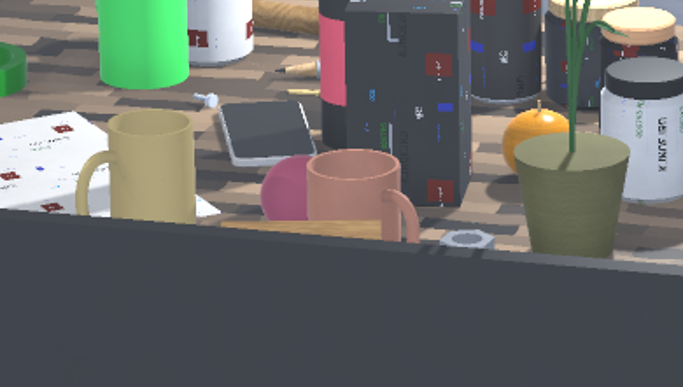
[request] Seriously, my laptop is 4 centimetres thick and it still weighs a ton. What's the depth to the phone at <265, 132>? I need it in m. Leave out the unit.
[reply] 4.42
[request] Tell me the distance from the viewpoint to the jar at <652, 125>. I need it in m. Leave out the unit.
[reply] 4.23
